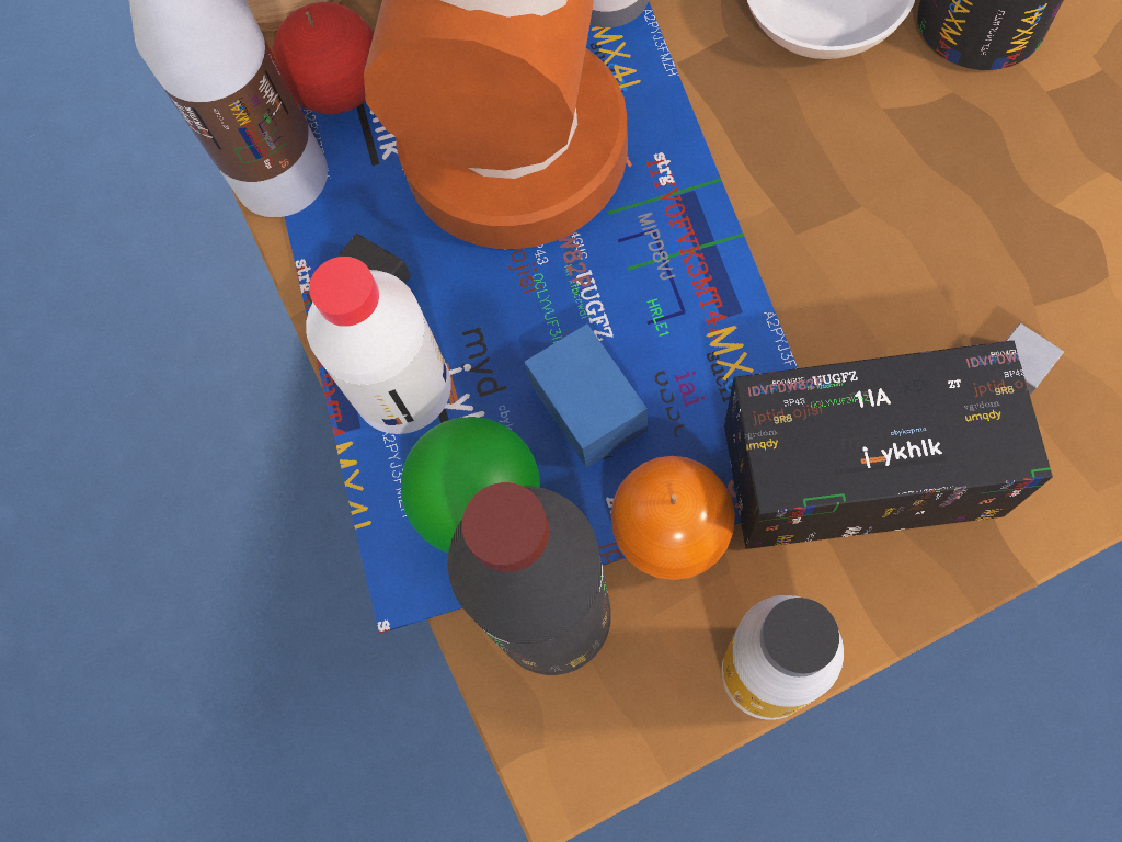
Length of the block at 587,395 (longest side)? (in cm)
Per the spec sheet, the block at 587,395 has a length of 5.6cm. 5.6
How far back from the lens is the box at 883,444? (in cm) 42.3
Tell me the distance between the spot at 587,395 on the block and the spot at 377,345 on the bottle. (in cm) 10
